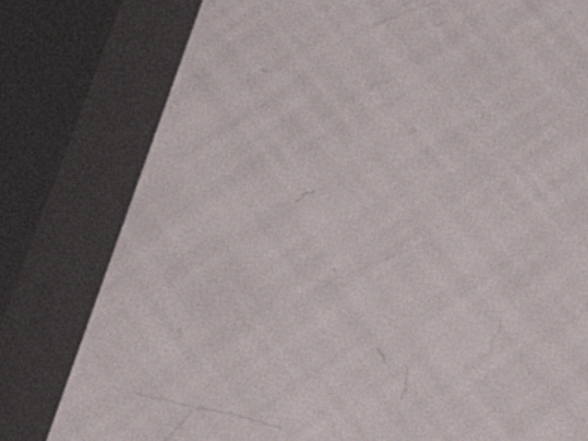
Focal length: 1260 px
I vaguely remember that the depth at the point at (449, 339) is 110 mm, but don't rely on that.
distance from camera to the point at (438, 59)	256 mm
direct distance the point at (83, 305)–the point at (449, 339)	69 mm
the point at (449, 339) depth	238 mm
